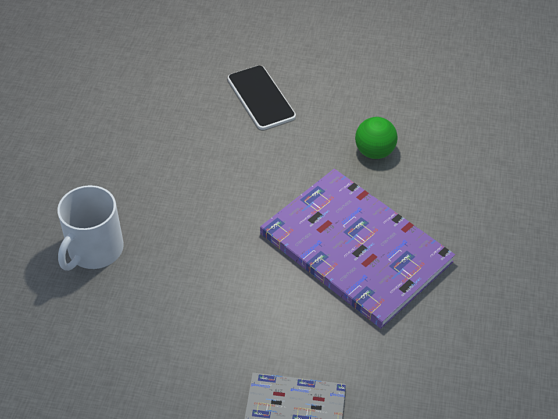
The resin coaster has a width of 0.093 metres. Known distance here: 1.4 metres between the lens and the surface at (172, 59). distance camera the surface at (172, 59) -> That's 1.4 metres.
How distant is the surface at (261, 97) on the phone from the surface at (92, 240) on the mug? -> 0.35 metres
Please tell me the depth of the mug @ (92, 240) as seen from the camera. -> 1.12 metres from the camera.
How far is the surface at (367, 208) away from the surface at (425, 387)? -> Straight line: 0.25 metres.
